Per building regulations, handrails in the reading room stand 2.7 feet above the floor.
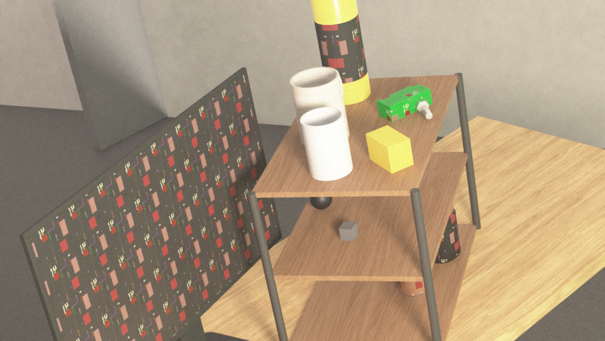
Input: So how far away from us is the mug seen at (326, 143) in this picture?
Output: 6 feet
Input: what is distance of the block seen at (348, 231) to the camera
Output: 6.5 feet
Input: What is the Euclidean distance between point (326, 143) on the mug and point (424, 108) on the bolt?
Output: 0.8 feet
